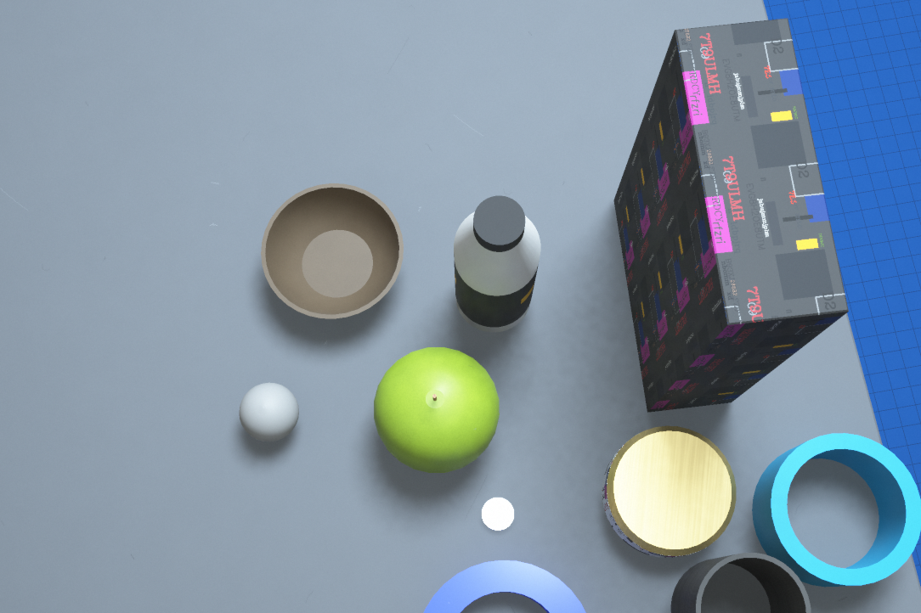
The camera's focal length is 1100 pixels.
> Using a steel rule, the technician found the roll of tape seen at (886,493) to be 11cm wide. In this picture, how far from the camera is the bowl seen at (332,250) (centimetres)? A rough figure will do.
82cm
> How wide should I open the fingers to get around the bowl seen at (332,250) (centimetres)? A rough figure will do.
10cm
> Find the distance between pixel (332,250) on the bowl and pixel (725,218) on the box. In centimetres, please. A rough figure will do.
35cm
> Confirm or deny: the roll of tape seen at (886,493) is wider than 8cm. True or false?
True
